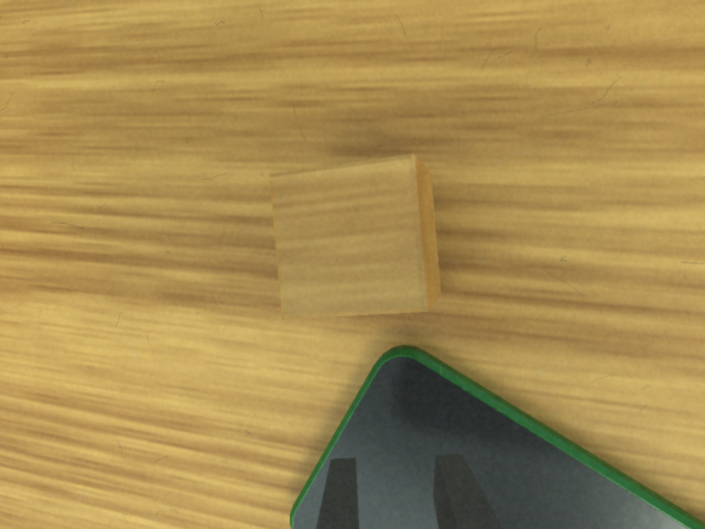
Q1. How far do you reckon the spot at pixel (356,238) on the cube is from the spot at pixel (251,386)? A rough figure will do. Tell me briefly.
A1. Somewhere around 8 cm.

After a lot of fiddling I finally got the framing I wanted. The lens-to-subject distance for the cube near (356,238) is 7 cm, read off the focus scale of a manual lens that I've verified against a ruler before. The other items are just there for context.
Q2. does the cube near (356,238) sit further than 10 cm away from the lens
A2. no

